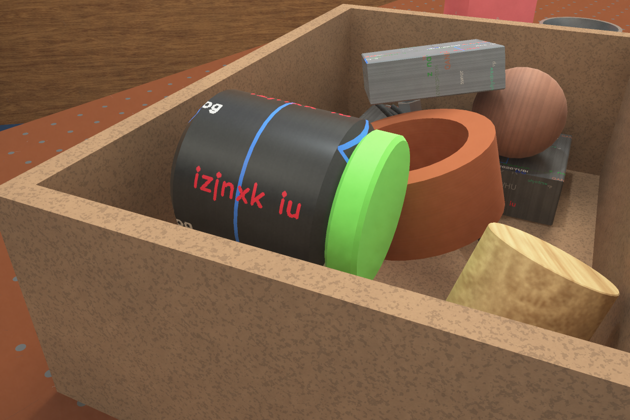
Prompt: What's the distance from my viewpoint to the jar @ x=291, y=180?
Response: 0.237m.

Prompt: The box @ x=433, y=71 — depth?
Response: 0.374m.

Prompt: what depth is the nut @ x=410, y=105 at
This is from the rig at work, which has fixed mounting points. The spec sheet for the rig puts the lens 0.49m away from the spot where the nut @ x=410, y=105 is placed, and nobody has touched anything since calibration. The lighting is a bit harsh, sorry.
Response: 0.49m.

